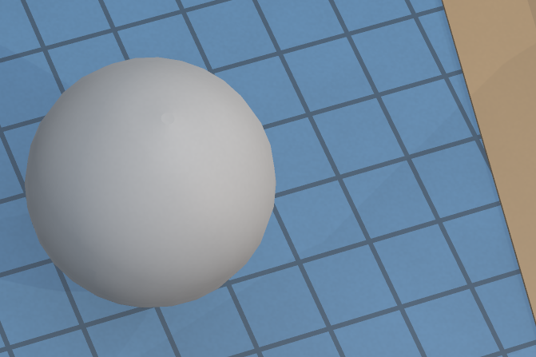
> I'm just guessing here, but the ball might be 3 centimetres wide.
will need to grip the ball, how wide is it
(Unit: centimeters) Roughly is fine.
4
